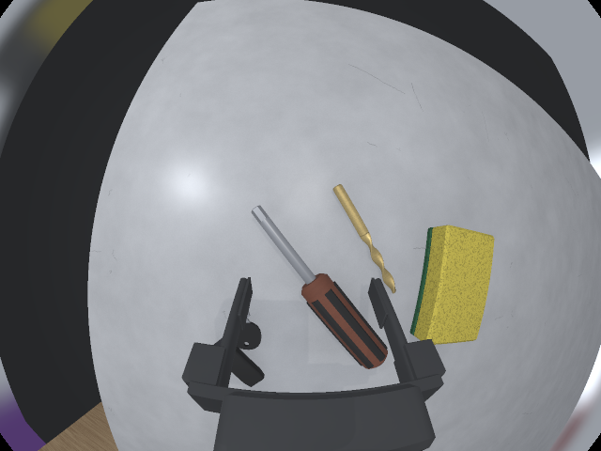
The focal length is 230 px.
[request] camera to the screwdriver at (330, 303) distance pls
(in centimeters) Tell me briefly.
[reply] Maybe 13.2 centimetres.
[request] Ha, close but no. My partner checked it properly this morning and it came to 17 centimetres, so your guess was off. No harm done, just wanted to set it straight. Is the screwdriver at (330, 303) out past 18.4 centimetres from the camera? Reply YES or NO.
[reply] NO
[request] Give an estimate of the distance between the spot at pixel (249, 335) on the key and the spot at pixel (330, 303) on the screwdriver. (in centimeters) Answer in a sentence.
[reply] It comes to 8.3 centimetres.
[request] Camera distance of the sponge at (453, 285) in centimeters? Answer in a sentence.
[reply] It's 16.8 centimetres away.
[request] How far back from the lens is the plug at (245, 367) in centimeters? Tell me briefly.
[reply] 17.8 centimetres from the camera.
